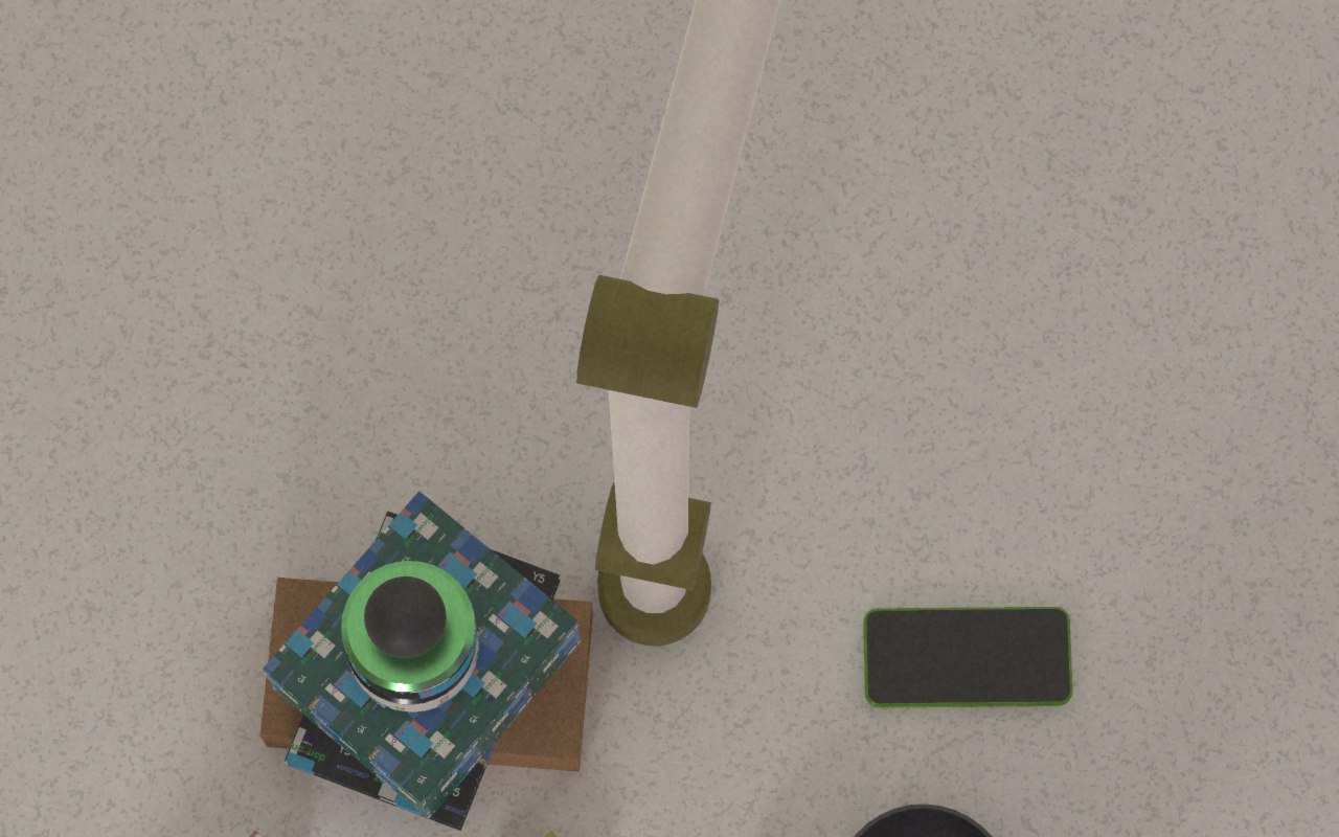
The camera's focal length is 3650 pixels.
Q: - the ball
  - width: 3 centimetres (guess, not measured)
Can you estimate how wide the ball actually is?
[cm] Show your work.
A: Distance ≈ 227.4 cm
Edges: (364, 617), (446, 617)
Apparent span = 446 - 364 = 82 px
Actual span = distance · apparent span / focal length = 227.4 · 82 / 3650 = 5.1 cm
